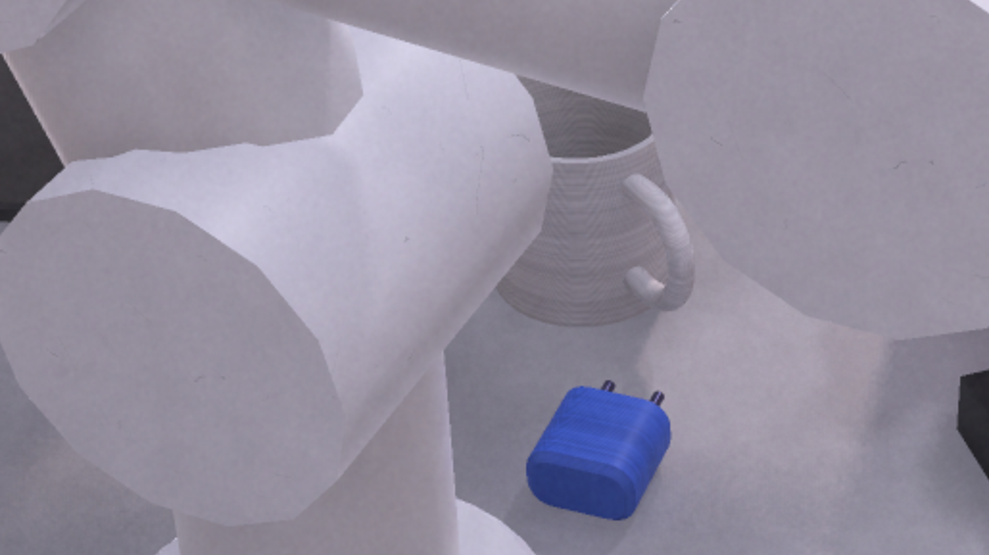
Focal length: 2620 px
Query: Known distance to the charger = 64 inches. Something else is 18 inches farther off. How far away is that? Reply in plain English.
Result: That comes to 82 inches.
